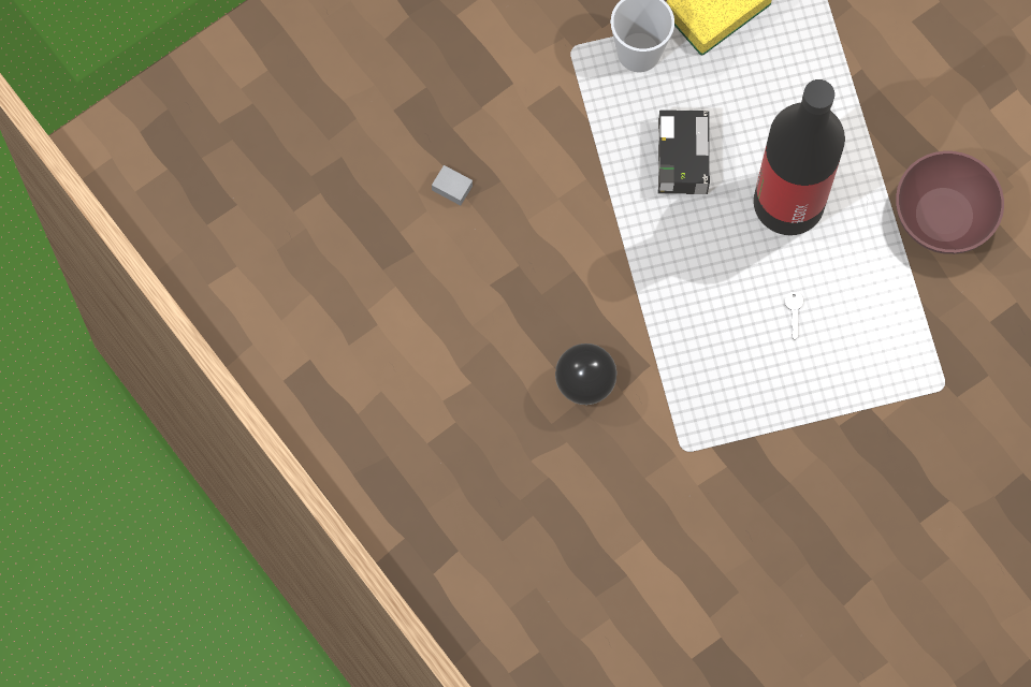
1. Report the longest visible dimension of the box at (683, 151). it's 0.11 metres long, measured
0.11 metres
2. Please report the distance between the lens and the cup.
3.93 metres
